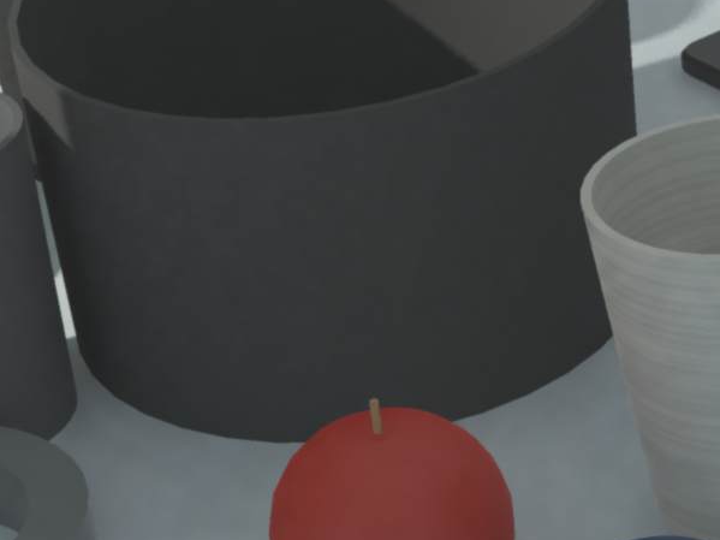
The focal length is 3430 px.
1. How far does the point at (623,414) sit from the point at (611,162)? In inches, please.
4.4 inches
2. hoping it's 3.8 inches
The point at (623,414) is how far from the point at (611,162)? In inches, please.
4.4 inches
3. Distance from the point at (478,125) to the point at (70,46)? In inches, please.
7.3 inches
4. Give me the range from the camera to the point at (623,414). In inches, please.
42.1 inches
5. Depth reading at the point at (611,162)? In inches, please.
38.8 inches
